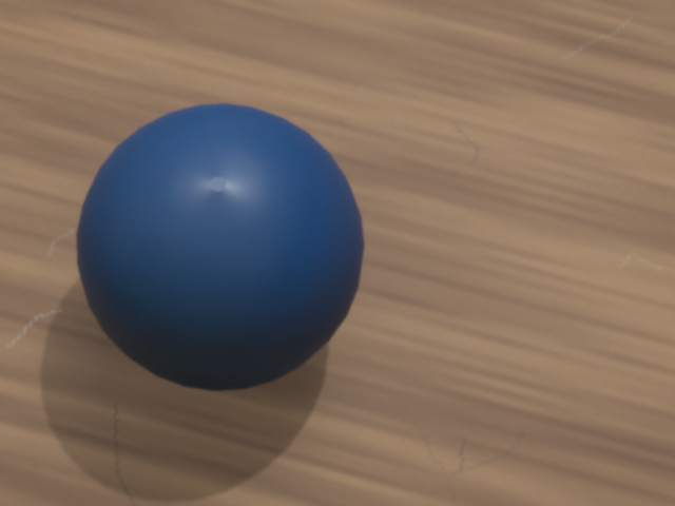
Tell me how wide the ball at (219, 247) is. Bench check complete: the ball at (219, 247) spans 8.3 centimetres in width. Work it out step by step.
True span = 8.3 cm (as stated)
No estimate is needed, so the answer is 8.3 cm.
